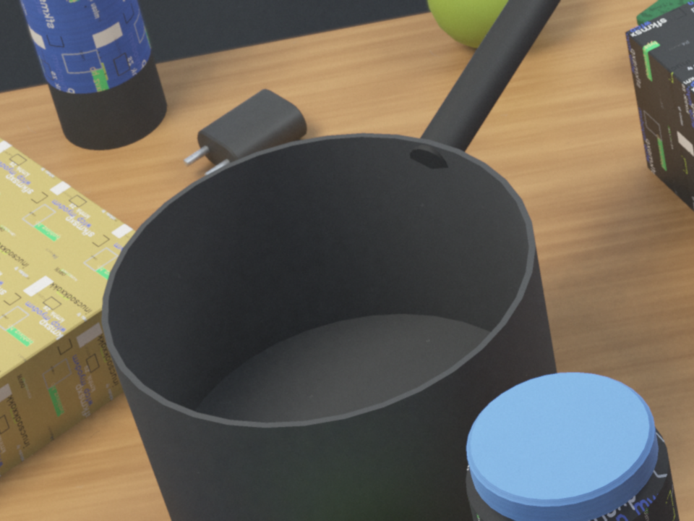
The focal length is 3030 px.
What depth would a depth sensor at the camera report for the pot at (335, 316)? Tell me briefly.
Roughly 151.1 cm from the viewpoint.
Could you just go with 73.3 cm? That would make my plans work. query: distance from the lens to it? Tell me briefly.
Roughly 151.1 cm from the viewpoint.
